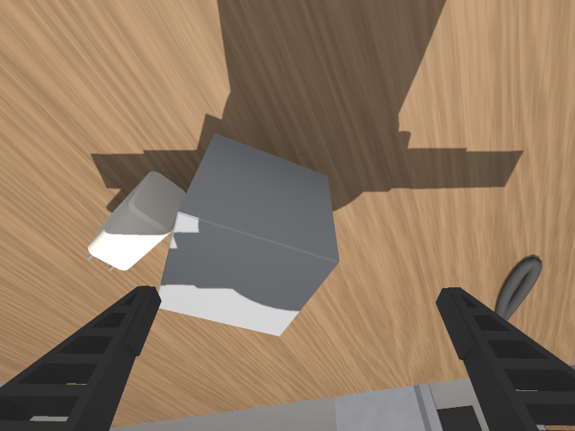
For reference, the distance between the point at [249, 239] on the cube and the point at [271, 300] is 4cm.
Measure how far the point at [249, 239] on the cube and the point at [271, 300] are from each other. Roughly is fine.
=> 4cm
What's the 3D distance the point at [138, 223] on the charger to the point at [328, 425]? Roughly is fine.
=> approx. 285cm
